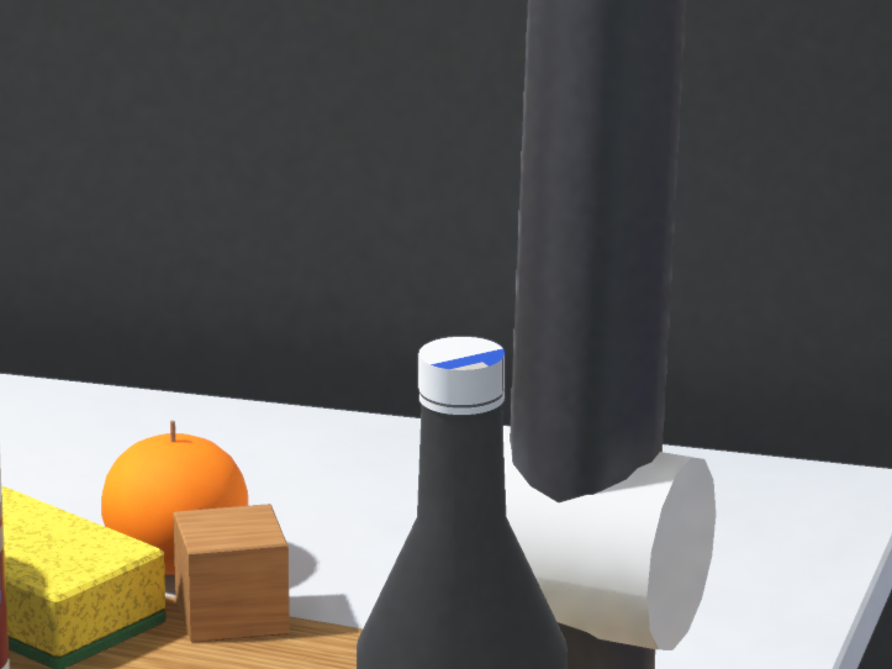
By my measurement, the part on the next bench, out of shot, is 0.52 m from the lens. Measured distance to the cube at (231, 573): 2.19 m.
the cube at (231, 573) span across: 0.05 m
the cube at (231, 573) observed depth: 2.19 m
